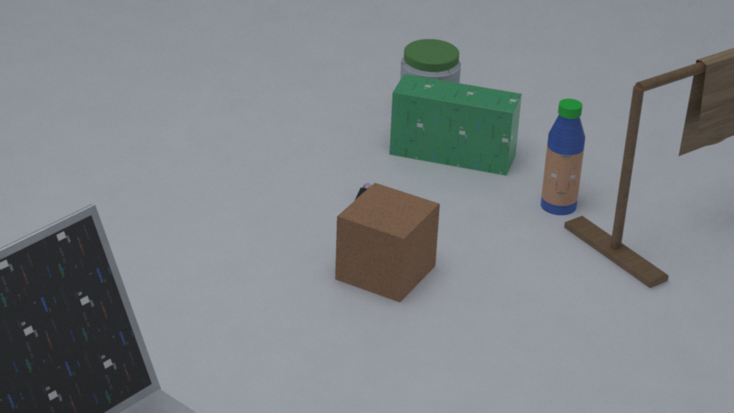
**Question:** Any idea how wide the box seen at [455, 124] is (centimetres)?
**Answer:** 11 cm

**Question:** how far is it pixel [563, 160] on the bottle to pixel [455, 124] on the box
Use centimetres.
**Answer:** 18 cm

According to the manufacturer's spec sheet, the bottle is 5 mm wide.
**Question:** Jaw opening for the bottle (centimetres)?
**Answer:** I think there's been a mix-up: it looks like 5 cm, not 5 mm.

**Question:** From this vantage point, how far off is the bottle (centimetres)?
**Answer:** 197 cm

